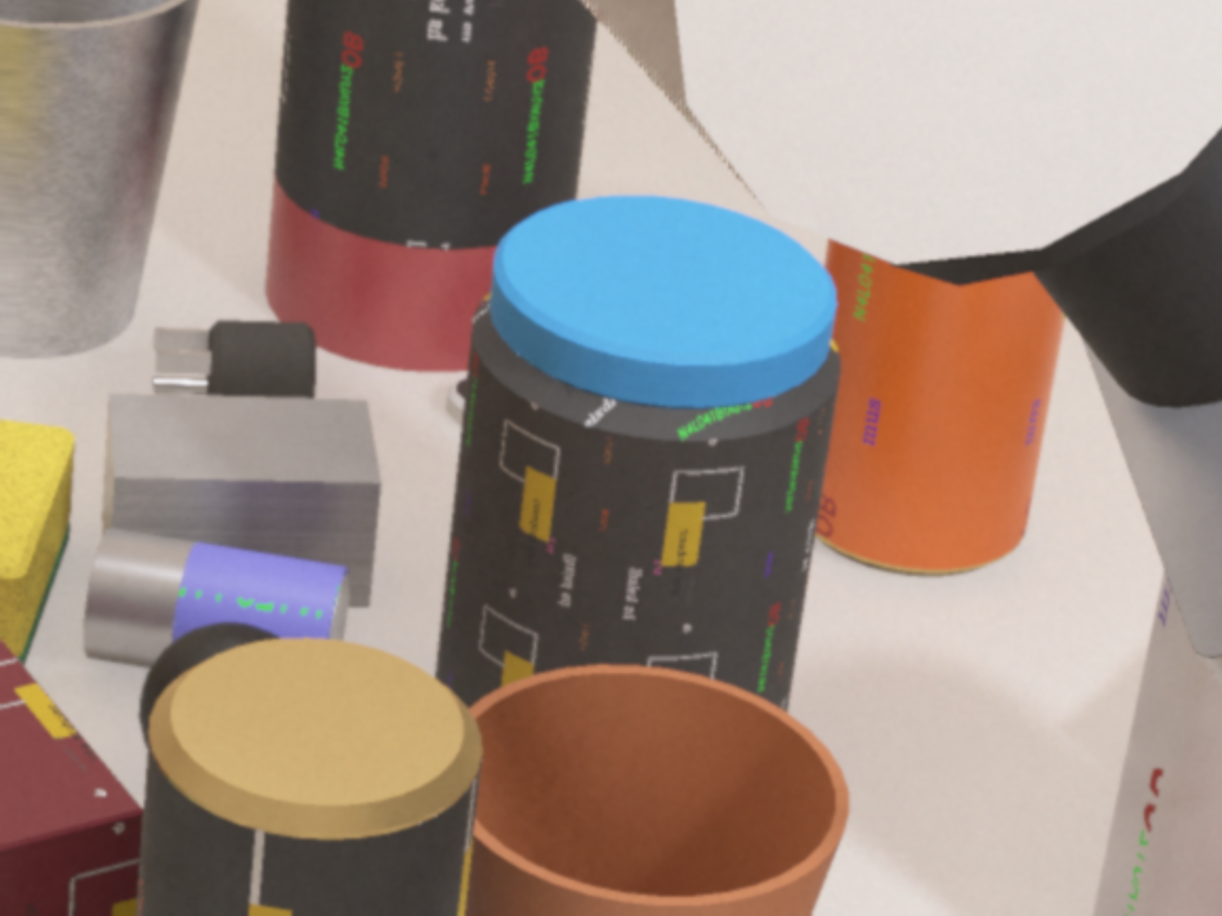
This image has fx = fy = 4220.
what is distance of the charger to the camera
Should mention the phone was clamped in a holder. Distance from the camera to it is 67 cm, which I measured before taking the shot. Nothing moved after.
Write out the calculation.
Depth ≈ 67.0 cm (from the question)
No estimate is needed, so the answer is 67.0 cm.
